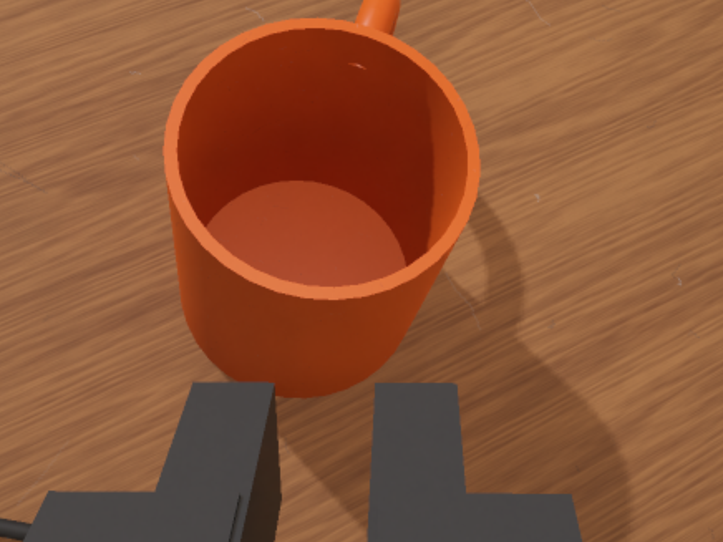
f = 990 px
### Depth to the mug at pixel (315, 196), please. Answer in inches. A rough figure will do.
13 in

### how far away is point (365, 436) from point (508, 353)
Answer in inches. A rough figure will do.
2 in

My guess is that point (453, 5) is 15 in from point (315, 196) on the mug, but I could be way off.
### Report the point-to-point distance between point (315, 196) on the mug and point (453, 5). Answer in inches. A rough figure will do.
4 in

